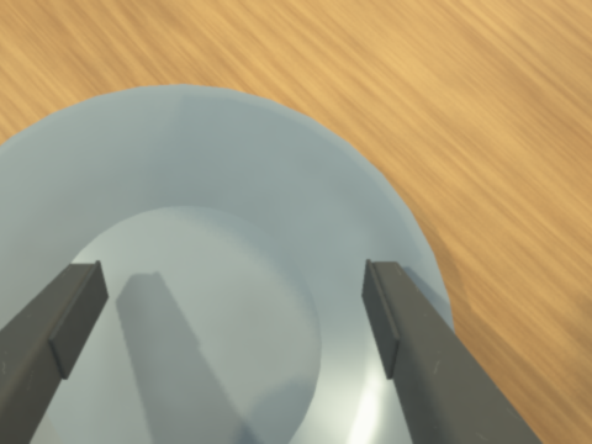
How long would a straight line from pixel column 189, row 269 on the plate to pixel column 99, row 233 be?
0.032 m
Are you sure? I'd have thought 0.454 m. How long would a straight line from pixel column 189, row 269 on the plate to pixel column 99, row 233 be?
0.032 m
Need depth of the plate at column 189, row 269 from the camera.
0.134 m
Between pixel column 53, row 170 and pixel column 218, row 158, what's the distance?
0.051 m
